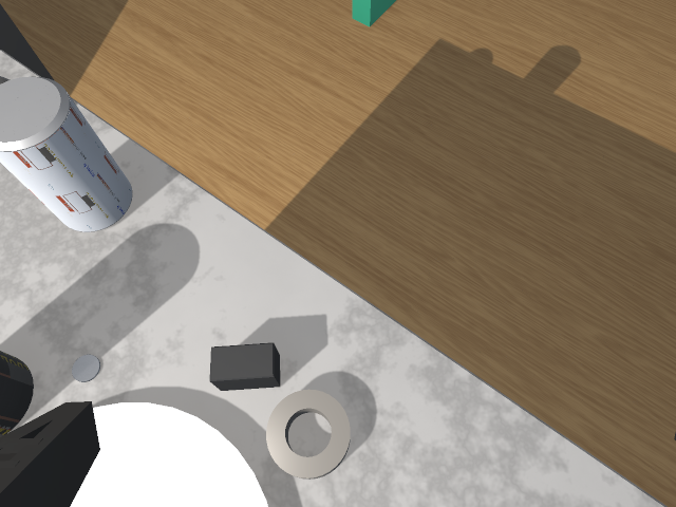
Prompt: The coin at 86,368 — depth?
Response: The depth is 15.4 in.

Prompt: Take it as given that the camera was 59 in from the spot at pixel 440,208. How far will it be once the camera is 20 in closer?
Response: That would be 39 in.

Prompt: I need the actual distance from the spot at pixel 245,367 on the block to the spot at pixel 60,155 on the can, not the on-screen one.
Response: It comes to 7.8 in.

